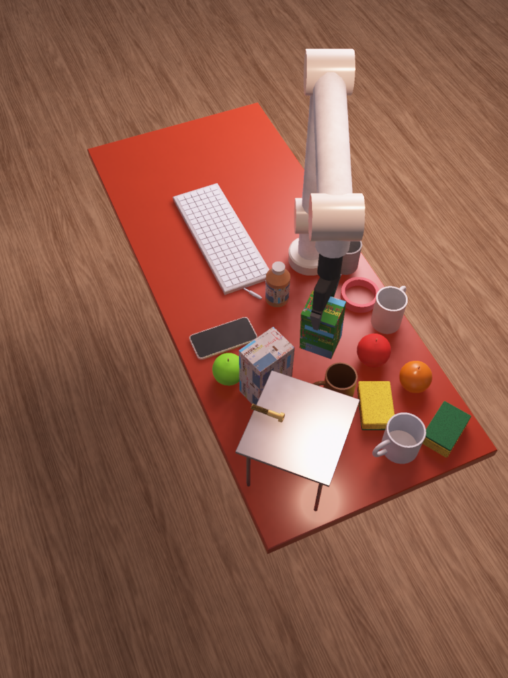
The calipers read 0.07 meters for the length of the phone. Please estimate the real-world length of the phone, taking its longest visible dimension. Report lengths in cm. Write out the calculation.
Actual size = 7.0 cm (as stated)
Answer: 7.0 cm
